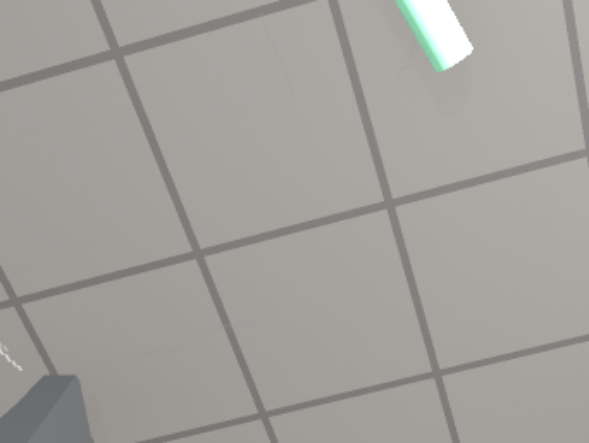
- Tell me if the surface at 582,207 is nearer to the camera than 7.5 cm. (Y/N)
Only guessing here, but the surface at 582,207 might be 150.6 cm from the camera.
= N
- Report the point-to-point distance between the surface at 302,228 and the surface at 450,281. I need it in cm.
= 2.5
